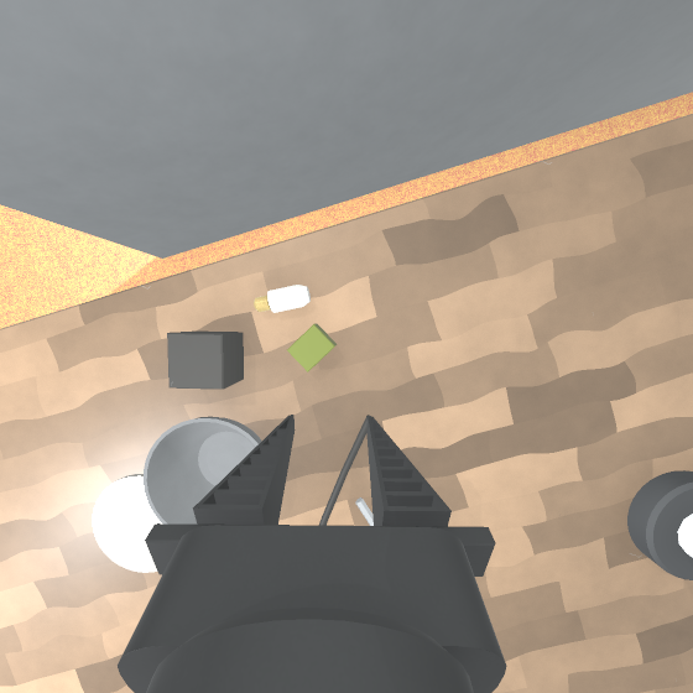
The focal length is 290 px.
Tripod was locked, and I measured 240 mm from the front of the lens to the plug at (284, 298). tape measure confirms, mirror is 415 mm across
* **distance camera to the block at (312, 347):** 238 mm
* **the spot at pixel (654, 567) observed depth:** 270 mm
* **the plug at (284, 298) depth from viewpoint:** 240 mm
